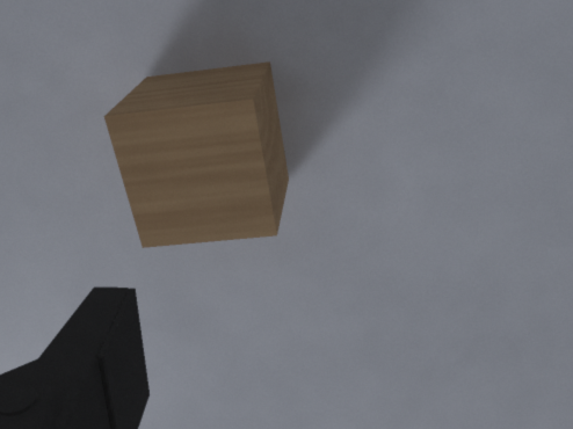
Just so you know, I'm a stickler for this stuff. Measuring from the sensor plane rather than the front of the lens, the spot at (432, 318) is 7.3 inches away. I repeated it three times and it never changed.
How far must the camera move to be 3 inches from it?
4.3 inches
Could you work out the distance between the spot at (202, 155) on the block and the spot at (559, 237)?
3.9 inches
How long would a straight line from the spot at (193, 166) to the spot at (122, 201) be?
1.9 inches
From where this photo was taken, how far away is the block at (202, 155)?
5.3 inches
